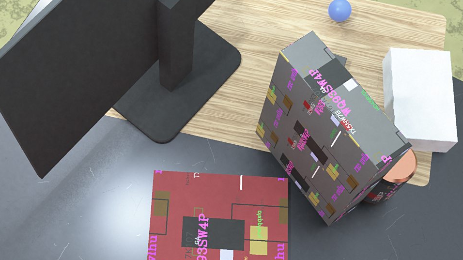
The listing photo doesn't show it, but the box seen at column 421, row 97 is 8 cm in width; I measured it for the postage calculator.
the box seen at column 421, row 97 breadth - 8 cm.
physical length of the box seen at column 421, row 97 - 13 cm.
